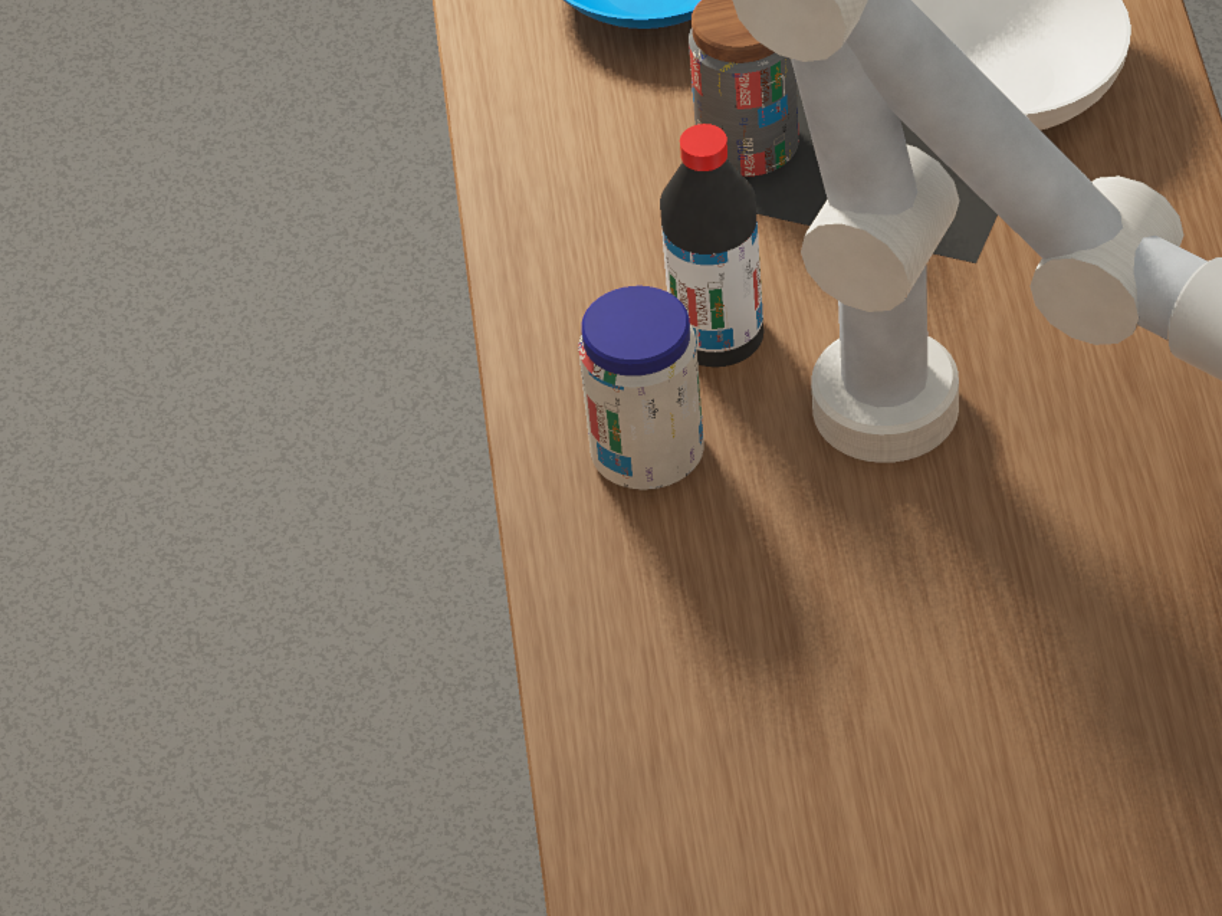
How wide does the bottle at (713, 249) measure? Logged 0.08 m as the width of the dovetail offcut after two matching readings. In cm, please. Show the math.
Depth ≈ 247.4 cm
Edge pixels: (663, 248), (757, 241)
Apparent size = √((757 - 663)² + (248 - 241)²) = 94 px
Focal length ≈ 3820 px
Actual size = depth × apparent size / focal length = 247.4 × 94 / 3820 = 6.1 cm
